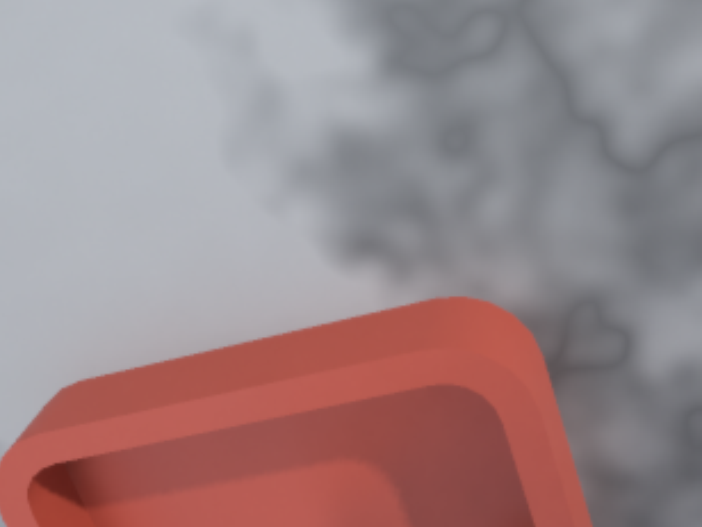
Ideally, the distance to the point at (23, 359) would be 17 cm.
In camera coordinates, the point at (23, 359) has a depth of 15.2 cm.
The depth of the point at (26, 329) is 15 cm.
